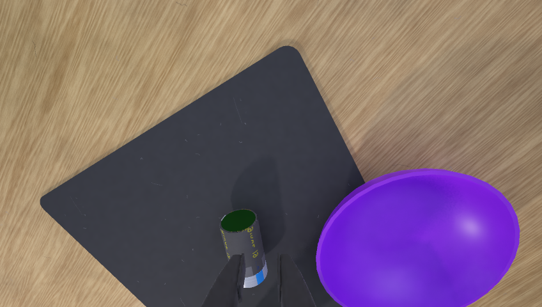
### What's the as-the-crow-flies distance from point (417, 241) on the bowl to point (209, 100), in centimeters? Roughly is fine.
~22 cm

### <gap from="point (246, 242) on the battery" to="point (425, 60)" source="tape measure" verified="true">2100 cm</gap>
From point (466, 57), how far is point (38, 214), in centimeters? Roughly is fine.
About 39 cm apart.

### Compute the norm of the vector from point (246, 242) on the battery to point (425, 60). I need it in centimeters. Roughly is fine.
Roughly 19 cm. The 2100 cm figure must have the wrong number or unit.

